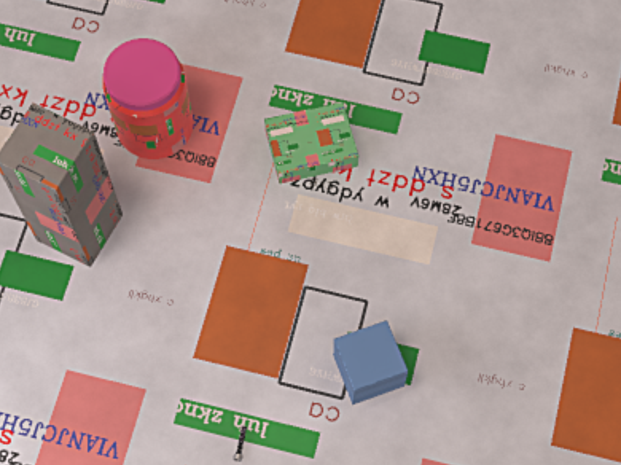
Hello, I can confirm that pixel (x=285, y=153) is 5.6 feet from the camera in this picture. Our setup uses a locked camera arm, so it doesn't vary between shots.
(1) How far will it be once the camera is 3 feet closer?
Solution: 2.6 feet.
